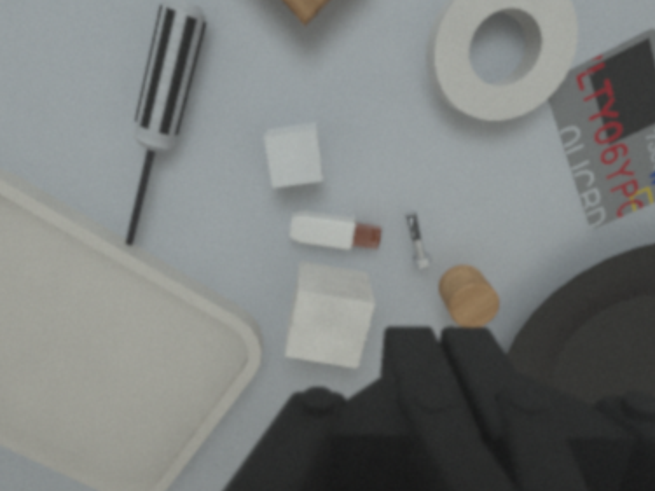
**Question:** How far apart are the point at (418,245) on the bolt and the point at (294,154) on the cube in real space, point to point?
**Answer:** 87 mm

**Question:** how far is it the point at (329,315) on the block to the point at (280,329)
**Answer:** 58 mm

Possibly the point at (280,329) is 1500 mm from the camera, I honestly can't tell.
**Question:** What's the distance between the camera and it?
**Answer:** 297 mm

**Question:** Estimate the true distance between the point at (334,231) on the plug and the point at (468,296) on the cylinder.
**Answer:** 78 mm

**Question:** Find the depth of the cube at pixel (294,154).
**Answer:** 235 mm

